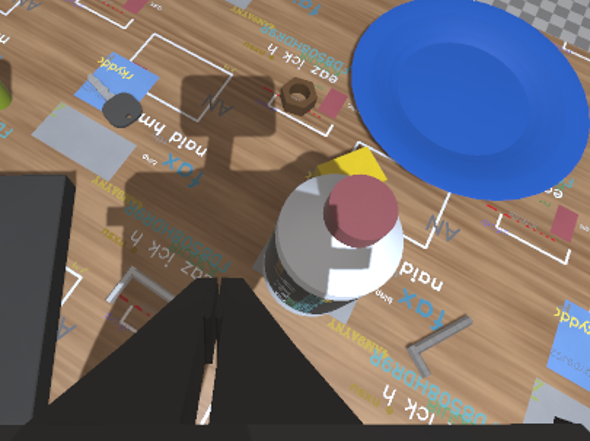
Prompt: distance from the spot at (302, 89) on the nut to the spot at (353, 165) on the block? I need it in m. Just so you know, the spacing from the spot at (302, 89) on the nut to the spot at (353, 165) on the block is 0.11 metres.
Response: 0.11

